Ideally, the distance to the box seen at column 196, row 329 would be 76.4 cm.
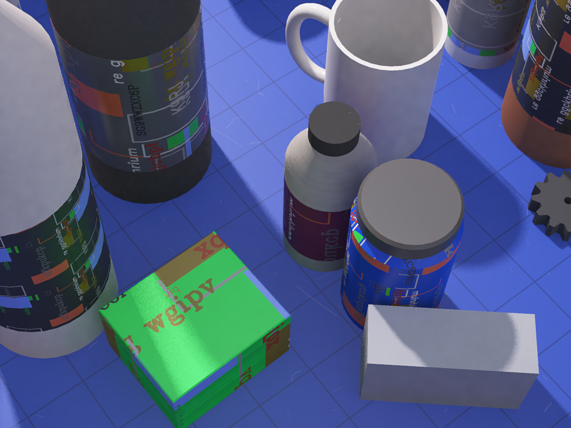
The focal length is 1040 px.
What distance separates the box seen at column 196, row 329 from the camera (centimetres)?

The camera sees the box seen at column 196, row 329 at a depth of 61.1 cm.

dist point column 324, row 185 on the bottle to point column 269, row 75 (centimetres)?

The straight-line distance between point column 324, row 185 on the bottle and point column 269, row 75 is 19.1 cm.

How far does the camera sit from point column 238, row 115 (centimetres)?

Along the camera's viewing axis, point column 238, row 115 is 75.6 cm out.

